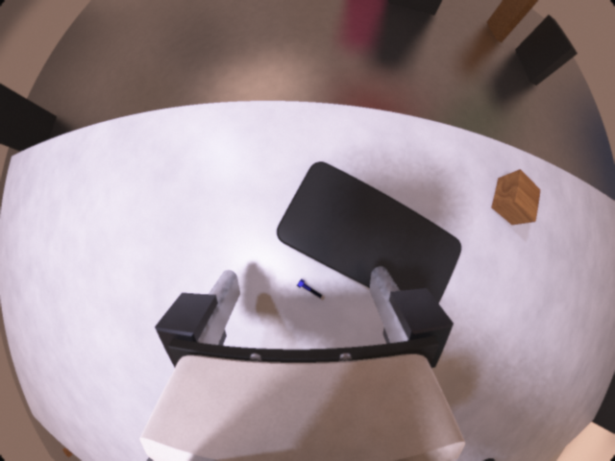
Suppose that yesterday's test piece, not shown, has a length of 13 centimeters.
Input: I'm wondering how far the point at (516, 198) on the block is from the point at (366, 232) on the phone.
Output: 14.9 centimeters
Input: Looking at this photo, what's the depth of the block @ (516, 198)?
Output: 15.4 centimeters
